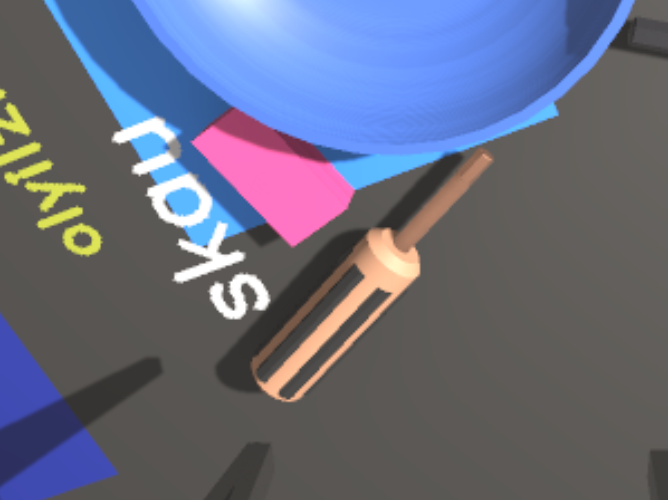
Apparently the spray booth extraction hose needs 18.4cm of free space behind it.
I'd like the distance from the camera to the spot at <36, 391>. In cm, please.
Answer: 32.9cm.
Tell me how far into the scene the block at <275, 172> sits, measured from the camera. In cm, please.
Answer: 25.7cm.
